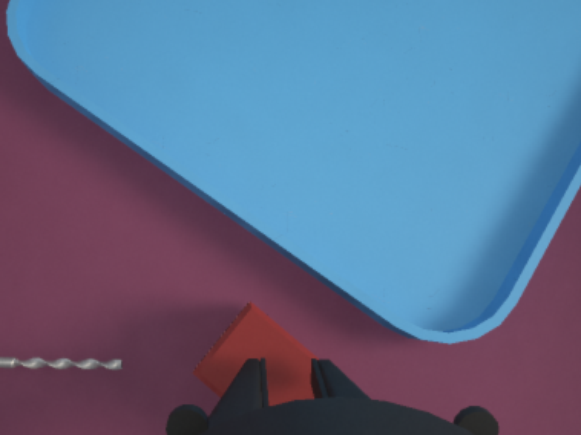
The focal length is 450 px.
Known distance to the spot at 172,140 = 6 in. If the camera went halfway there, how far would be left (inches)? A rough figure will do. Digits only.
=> 3
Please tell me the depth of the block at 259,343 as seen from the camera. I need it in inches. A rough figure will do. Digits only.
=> 5
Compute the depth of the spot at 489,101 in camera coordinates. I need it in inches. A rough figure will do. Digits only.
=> 7
